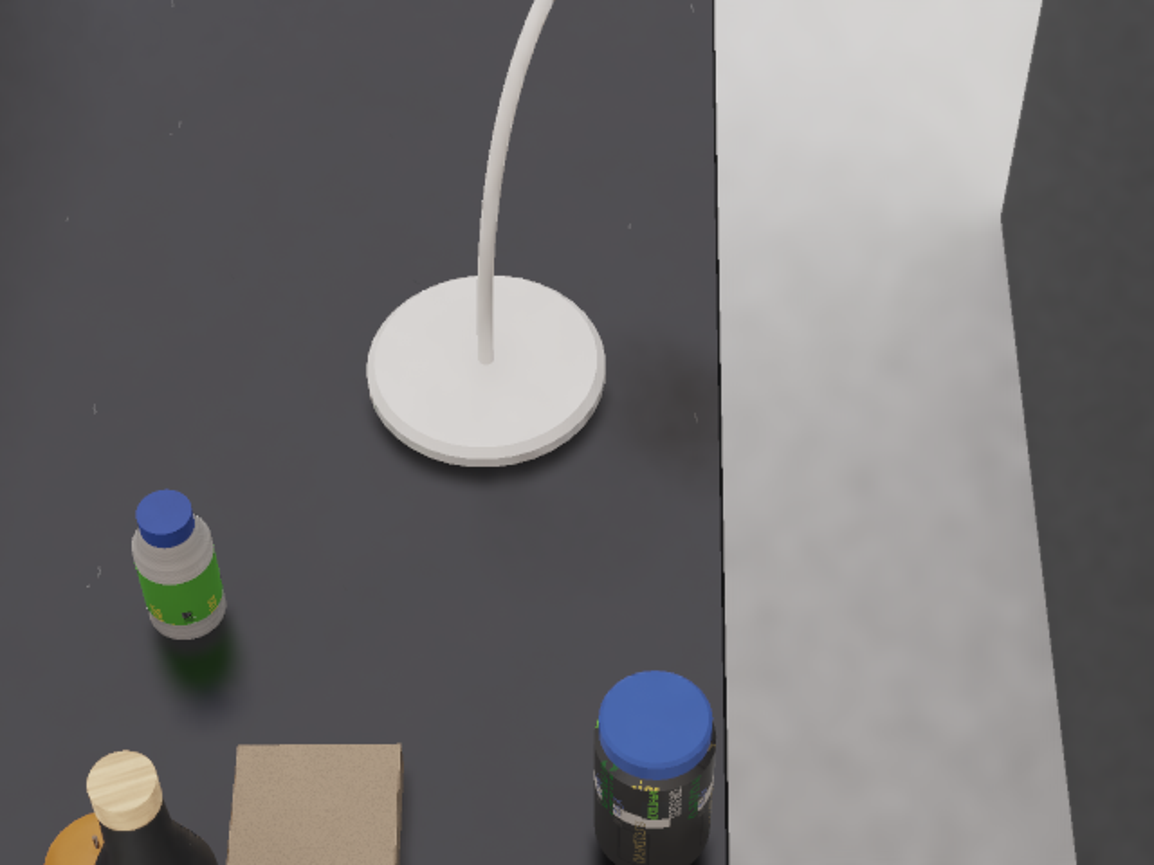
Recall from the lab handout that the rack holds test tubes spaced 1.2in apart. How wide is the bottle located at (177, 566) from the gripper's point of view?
about 1.7in

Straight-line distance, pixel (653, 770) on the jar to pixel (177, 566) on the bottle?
about 11.8in

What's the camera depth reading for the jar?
about 45.6in

